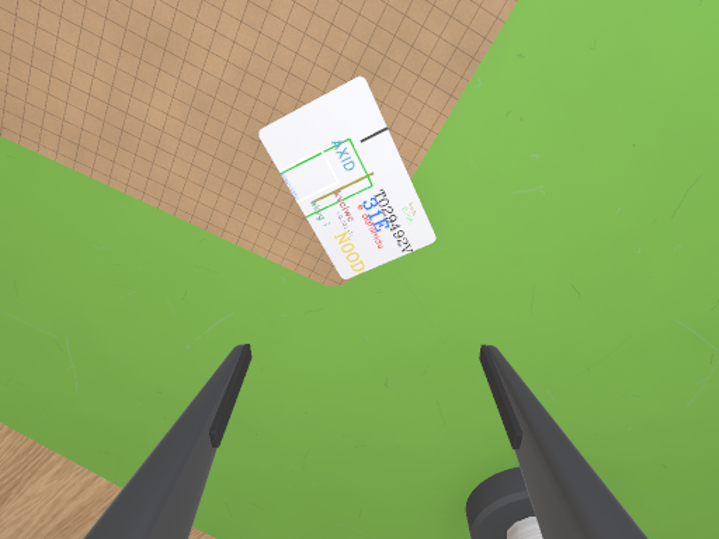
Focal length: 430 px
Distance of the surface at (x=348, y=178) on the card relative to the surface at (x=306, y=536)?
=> 11.5 inches.
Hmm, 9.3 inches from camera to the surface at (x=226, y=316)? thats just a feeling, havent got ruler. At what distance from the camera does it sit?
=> 9.6 inches.
